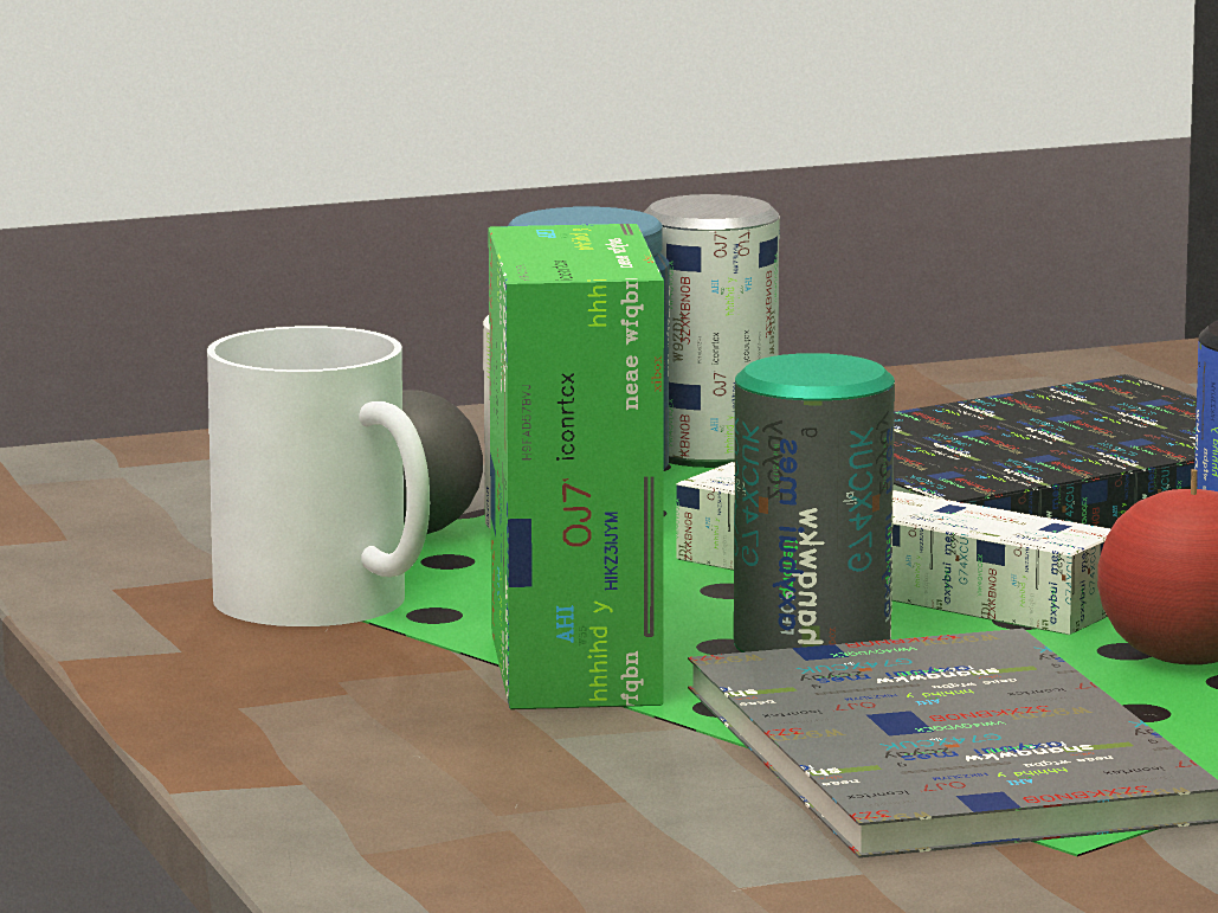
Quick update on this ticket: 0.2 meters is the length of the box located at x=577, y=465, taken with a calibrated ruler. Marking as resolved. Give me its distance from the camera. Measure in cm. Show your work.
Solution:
Real size ≈ 20.0 cm (your figure)
Endpoints: (576, 225), (576, 707)
Apparent size = 707 - 225 = 482 px
Focal length ≈ 4820 px
Depth = focal length · real size / apparent size = 4820 · 20.0 / 482 = 200.0 cm
